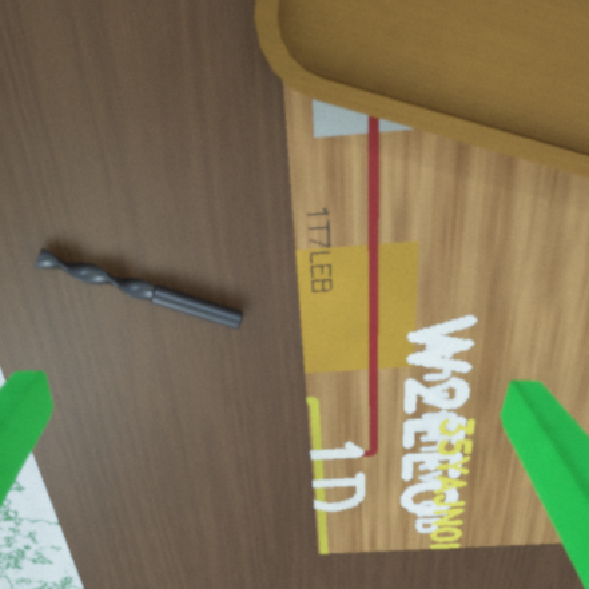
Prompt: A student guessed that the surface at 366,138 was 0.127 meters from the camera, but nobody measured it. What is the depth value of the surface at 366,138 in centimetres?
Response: 14.8 centimetres

